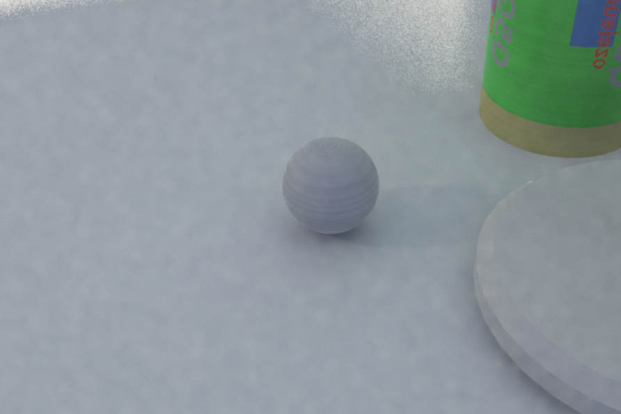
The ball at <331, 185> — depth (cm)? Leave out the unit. 26.3
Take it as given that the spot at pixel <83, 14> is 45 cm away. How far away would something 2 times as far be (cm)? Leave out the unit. 90
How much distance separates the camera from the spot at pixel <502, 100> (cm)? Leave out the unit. 32.1
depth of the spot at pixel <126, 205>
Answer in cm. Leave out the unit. 30.4
